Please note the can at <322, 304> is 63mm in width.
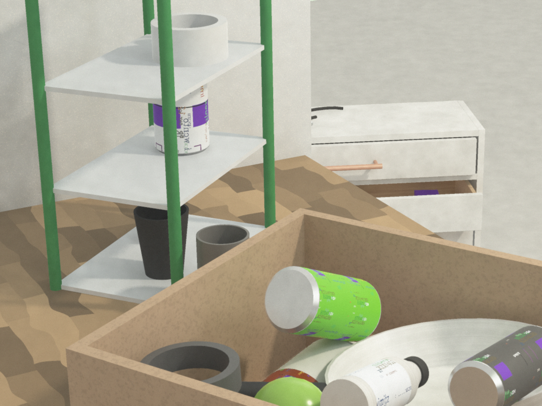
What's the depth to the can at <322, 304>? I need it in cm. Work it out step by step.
Real size = 6.3 cm, as given
Edge pixels: (317, 337), (328, 272)
Apparent size = sqrt((328 - 317)^2 + (337 - 272)^2) = 66 px
Focal length: about 1330 px
Depth = focal length * real size / apparent size = 1330 * 6.3 / 66 = 127.0 cm
